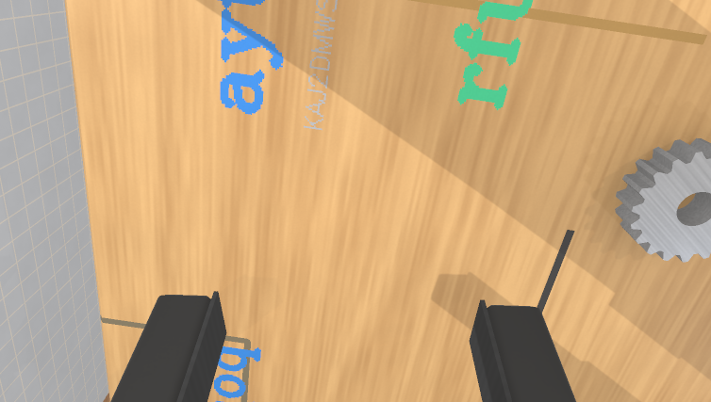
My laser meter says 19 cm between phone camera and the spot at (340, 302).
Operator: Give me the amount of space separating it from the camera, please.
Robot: 19 cm
